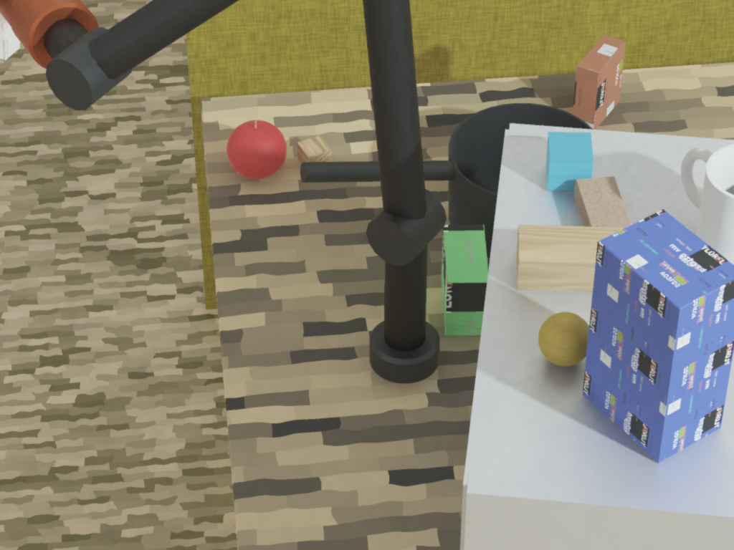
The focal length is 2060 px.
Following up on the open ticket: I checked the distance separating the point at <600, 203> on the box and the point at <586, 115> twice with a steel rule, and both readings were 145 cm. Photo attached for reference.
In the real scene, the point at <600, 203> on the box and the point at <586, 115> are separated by 145 cm, point to point.
